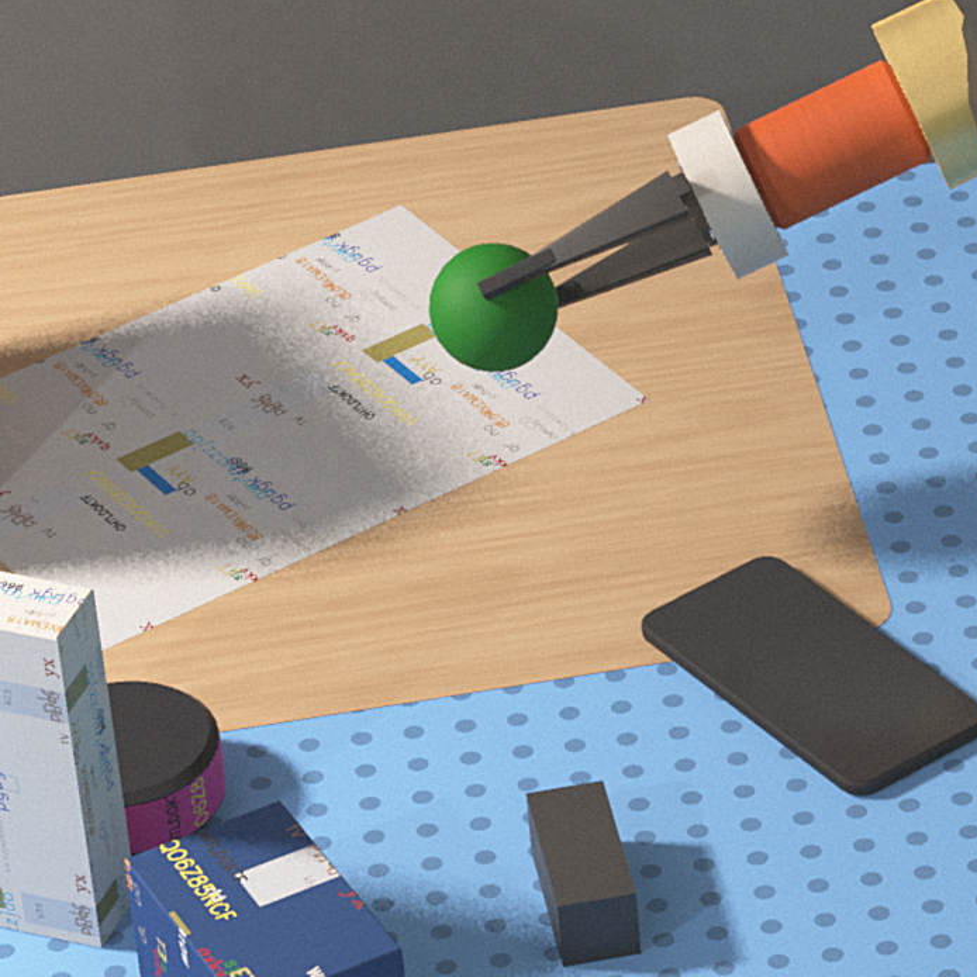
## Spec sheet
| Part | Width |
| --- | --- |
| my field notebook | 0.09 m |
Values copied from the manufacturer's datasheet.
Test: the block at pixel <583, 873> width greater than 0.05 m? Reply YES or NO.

NO.

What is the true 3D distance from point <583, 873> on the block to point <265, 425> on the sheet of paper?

Around 0.41 m.

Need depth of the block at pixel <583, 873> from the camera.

Around 2.77 m.

